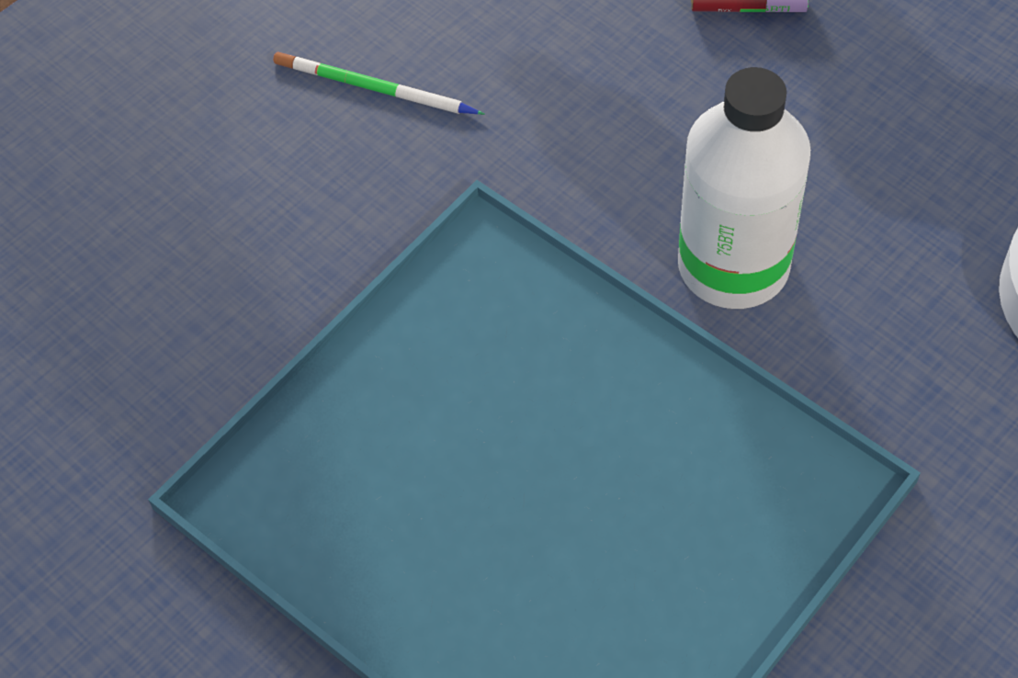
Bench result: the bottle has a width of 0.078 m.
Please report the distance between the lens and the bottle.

approx. 1.128 m

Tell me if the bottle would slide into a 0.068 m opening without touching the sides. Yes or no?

no

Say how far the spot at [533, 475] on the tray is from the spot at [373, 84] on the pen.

approx. 0.352 m

